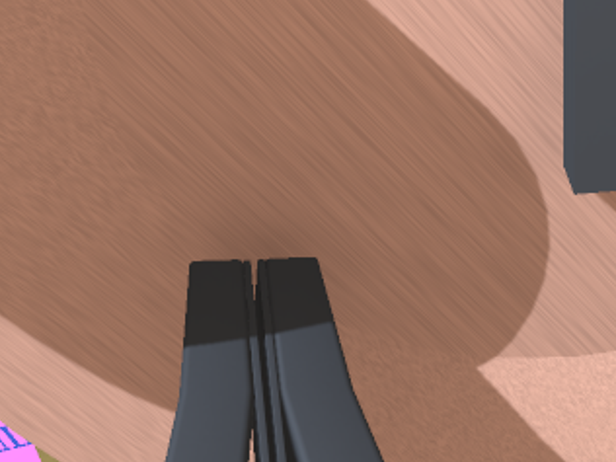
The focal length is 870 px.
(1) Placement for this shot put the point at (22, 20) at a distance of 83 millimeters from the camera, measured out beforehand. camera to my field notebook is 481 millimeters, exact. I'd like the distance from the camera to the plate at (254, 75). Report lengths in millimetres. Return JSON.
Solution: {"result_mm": 88}
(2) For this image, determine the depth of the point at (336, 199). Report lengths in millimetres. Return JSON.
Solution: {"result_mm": 97}
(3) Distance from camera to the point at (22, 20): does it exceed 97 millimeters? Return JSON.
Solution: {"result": false}
